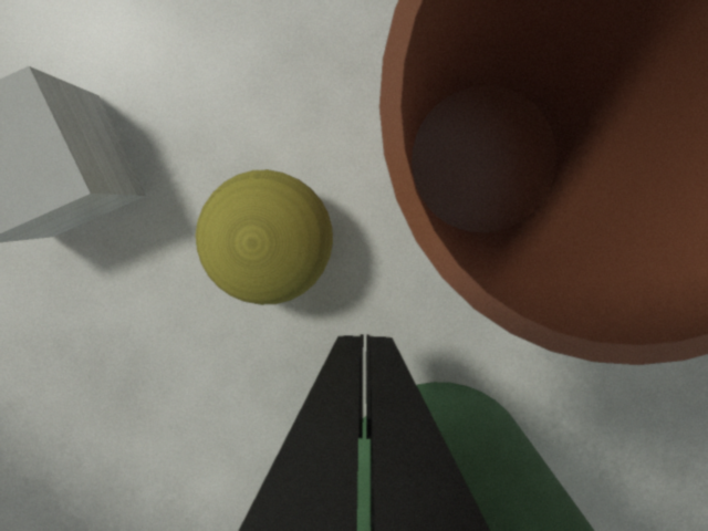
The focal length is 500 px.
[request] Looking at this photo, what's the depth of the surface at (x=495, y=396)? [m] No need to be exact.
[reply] Approximately 0.18 meters
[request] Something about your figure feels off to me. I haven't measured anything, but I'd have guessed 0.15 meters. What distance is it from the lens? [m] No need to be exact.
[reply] Approximately 0.18 meters
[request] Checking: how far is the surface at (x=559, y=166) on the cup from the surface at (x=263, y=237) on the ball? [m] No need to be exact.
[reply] Approximately 0.1 meters
